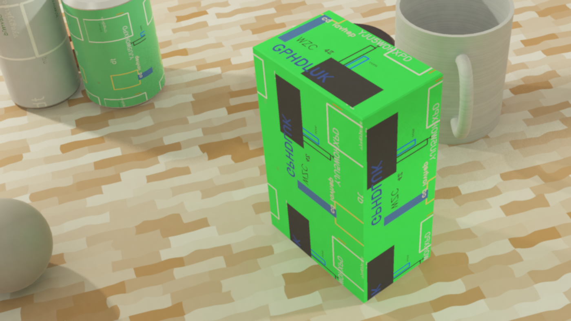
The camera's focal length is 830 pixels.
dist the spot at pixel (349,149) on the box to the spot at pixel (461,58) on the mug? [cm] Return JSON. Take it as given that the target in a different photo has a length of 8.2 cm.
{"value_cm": 17.7}
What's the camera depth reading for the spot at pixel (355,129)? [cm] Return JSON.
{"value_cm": 46.8}
